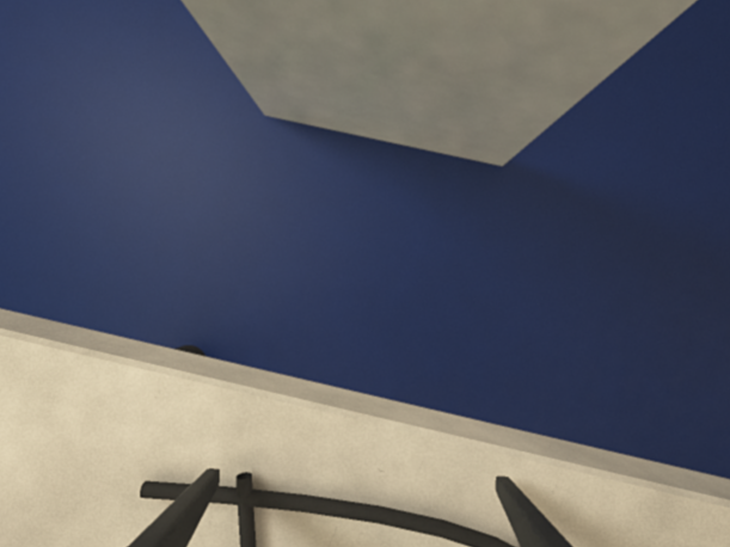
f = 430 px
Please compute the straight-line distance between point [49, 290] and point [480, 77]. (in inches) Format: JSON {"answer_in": 41.4}
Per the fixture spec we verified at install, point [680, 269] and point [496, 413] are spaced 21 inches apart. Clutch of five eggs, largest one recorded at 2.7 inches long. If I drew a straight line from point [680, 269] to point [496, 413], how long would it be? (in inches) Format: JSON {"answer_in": 21}
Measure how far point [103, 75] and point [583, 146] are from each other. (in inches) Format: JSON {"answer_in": 45}
